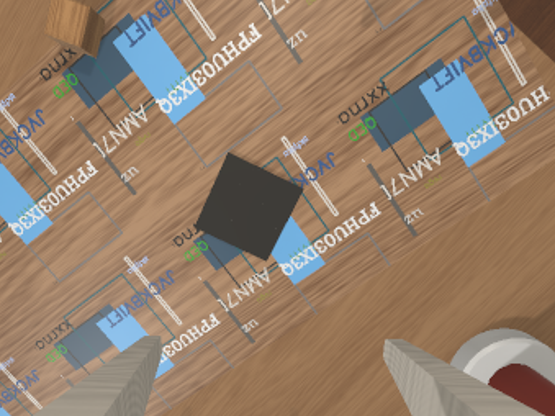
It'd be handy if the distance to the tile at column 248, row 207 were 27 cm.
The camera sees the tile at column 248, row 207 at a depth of 29 cm.
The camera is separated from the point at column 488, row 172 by 31 cm.
